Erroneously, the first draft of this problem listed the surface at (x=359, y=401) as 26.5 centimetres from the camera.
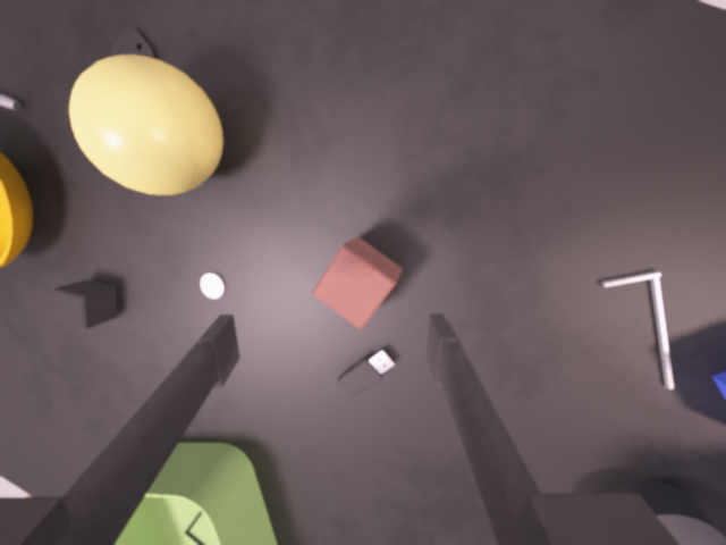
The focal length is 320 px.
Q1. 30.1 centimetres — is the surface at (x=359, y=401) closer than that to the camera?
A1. Yes.

